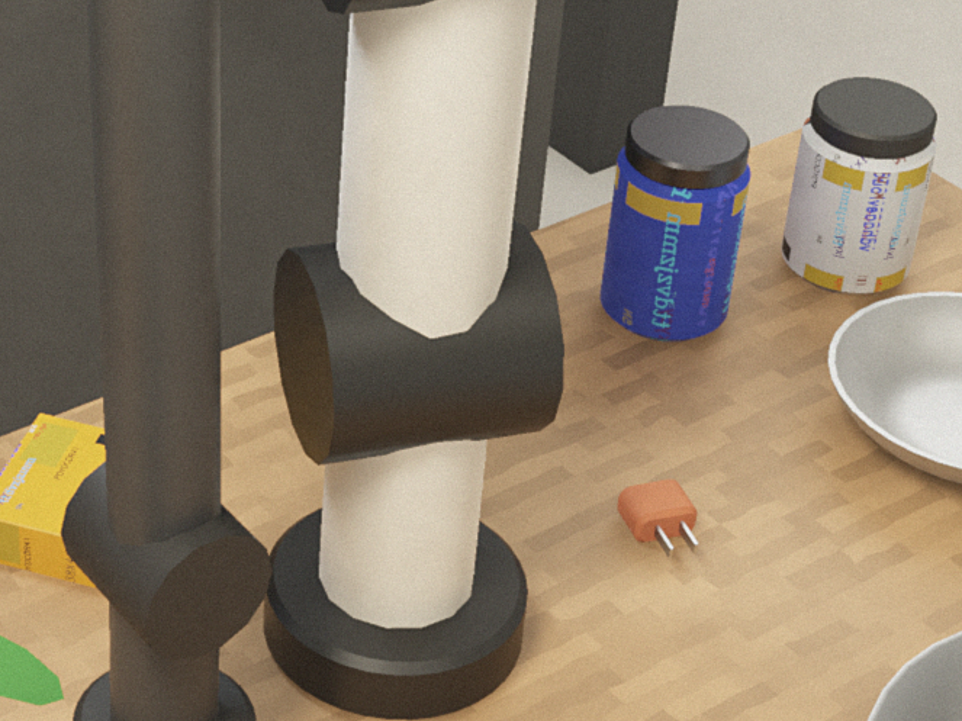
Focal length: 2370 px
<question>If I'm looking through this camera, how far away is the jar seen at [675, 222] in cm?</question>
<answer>122.5</answer>
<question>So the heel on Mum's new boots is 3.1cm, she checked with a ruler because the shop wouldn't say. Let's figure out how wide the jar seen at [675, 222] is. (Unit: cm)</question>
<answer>6.7</answer>
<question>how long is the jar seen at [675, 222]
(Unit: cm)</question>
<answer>12.5</answer>
